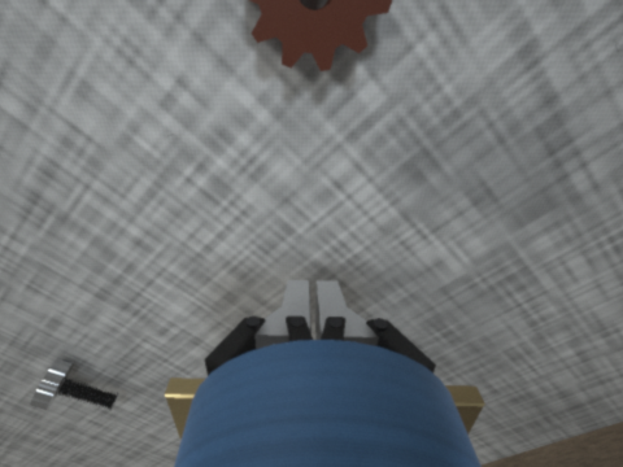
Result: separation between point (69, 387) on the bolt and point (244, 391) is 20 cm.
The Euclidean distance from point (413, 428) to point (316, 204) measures 10.2 cm.
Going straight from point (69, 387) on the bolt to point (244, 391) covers 20 cm.
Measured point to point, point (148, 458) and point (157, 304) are 20.8 cm apart.
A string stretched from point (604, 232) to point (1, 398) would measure 40.1 cm.
